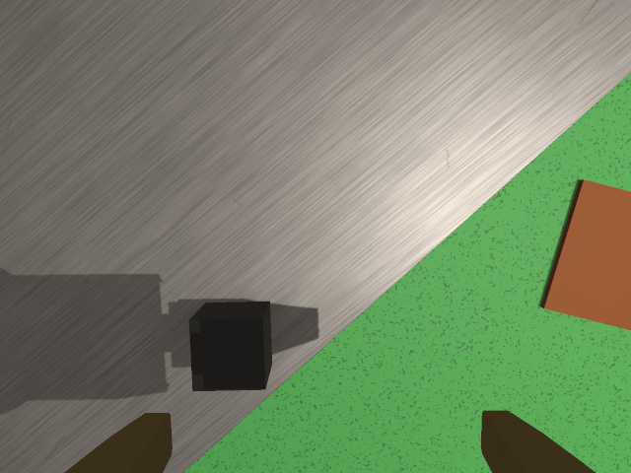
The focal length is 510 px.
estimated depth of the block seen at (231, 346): 0.255 m.
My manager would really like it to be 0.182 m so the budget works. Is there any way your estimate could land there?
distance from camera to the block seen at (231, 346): 0.255 m.
